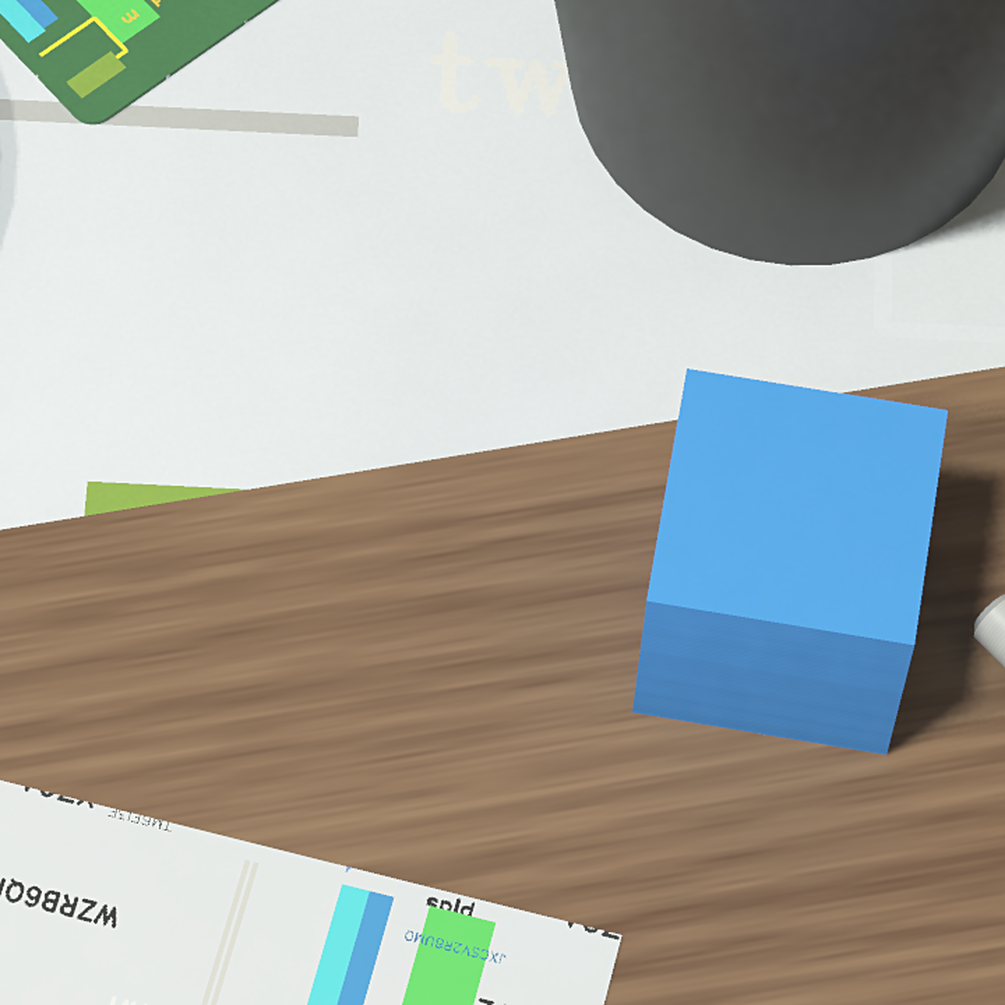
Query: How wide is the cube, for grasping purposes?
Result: about 3.2 cm
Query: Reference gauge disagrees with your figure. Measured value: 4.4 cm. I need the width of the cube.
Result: 4.4 cm
